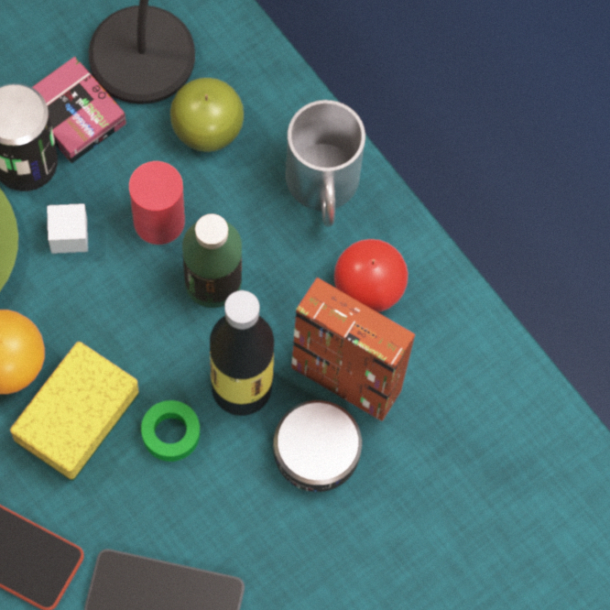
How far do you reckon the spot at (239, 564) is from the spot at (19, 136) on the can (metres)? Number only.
0.46

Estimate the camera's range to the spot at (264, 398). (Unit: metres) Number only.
2.01

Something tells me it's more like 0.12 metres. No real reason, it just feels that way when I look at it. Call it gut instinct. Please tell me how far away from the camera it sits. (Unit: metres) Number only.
2.01

